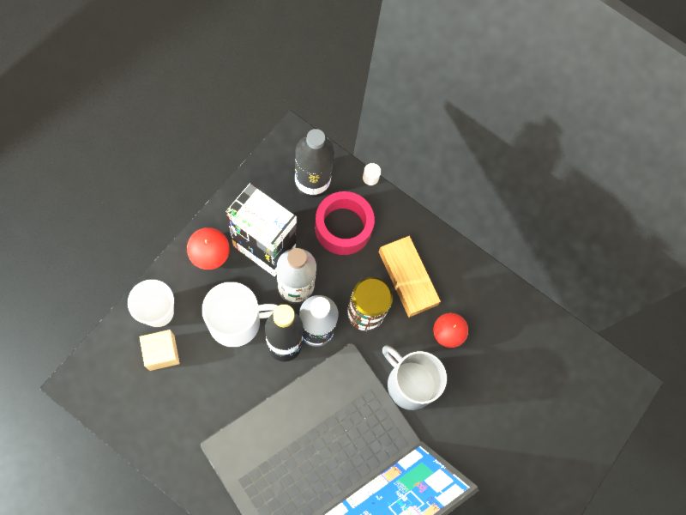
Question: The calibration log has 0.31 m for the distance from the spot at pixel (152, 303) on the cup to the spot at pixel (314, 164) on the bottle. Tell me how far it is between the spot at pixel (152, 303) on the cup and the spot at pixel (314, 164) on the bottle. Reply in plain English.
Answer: Measured point to point, the spot at pixel (152, 303) on the cup and the spot at pixel (314, 164) on the bottle are 0.31 m apart.

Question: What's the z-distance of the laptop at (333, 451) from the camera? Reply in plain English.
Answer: The depth of the laptop at (333, 451) is 1.04 m.

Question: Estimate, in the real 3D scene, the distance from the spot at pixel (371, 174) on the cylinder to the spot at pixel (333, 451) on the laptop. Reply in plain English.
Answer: Taking depth into account, the spot at pixel (371, 174) on the cylinder and the spot at pixel (333, 451) on the laptop are 0.41 m apart.

